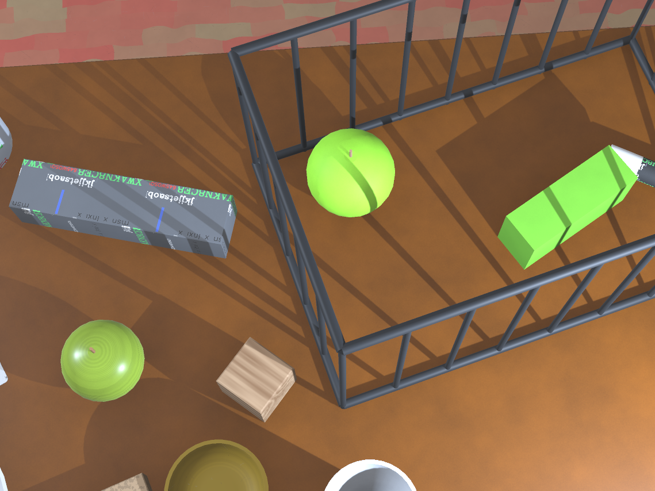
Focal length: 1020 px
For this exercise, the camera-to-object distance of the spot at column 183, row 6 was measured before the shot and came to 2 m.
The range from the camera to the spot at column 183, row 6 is 2 m.
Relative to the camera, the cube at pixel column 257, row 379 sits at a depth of 0.789 m.
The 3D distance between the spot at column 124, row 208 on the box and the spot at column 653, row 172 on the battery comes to 0.449 m.
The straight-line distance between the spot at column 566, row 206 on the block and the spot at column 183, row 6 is 1.342 m.
